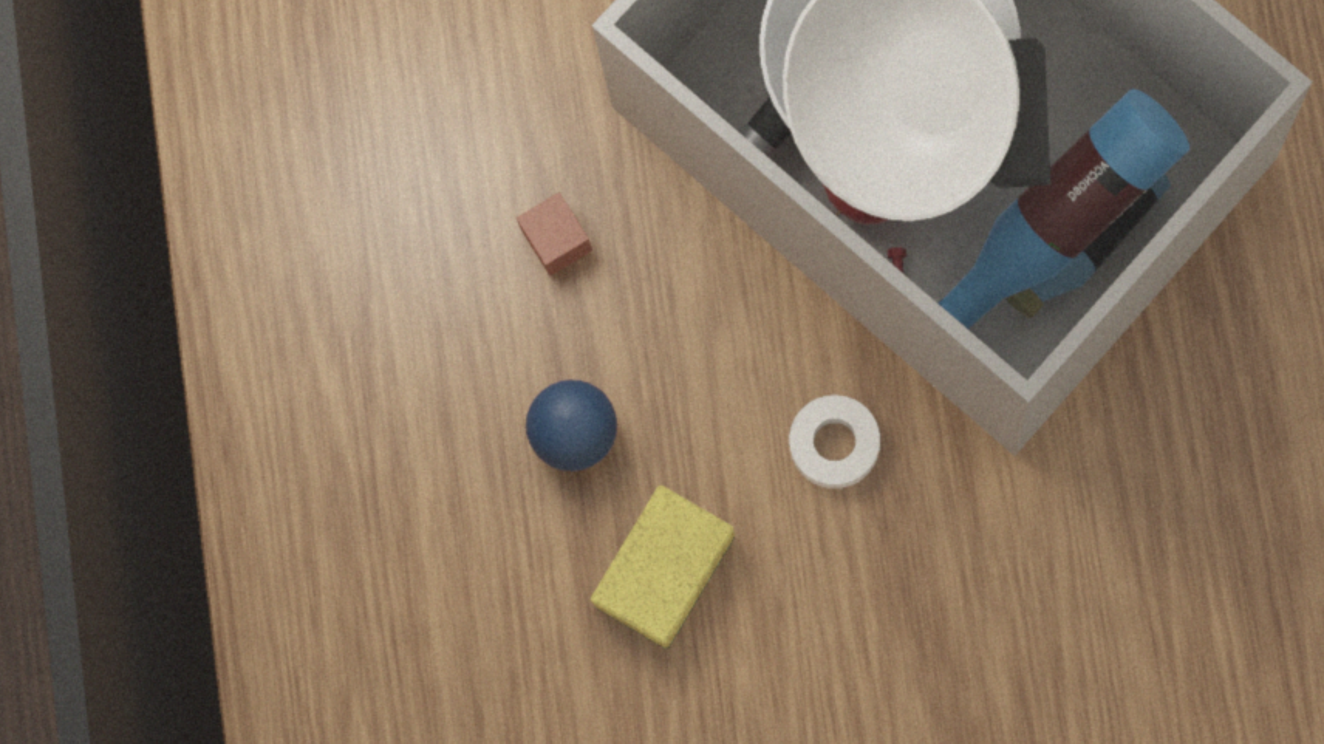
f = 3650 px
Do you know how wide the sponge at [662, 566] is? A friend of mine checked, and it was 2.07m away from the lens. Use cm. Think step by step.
Distance = 207.0 cm (given)
Edge pixels: (623, 543), (703, 590)
Apparent size = sqrt((703 - 623)^2 + (590 - 543)^2) = 93 px
True size = distance * apparent size / focal length = 207.0 * 93 / 3650 = 5.3 cm
